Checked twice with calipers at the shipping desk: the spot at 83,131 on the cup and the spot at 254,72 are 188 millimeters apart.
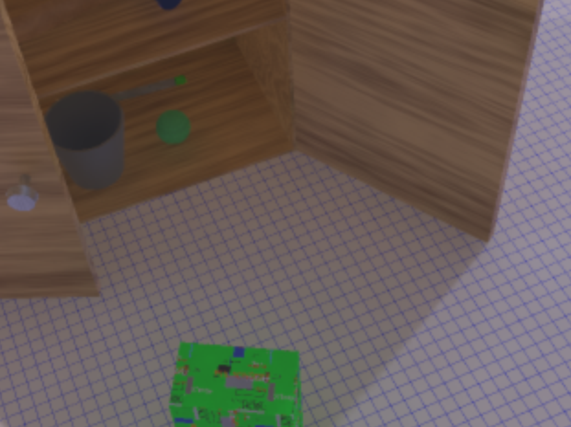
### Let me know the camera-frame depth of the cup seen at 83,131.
1000 millimeters

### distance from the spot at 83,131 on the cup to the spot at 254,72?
188 millimeters

